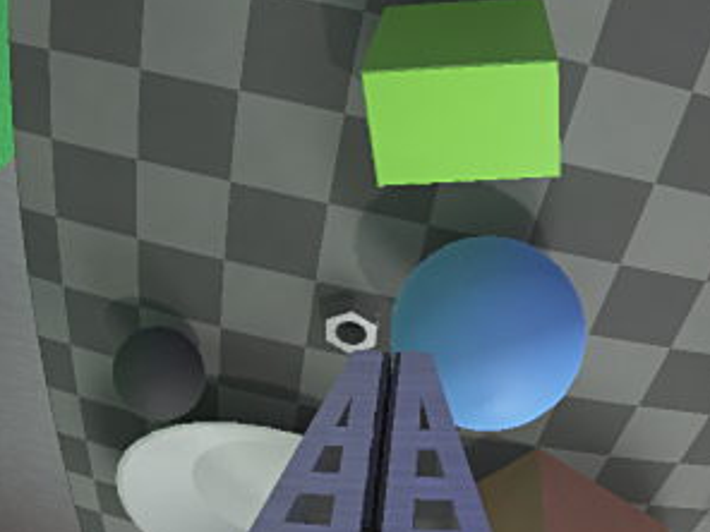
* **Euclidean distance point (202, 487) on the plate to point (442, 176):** 262 mm.
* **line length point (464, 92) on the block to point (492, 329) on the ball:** 76 mm.
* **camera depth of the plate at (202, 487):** 390 mm.
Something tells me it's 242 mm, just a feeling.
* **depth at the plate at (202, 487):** 390 mm.
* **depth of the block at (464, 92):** 183 mm.
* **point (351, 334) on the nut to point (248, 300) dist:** 44 mm.
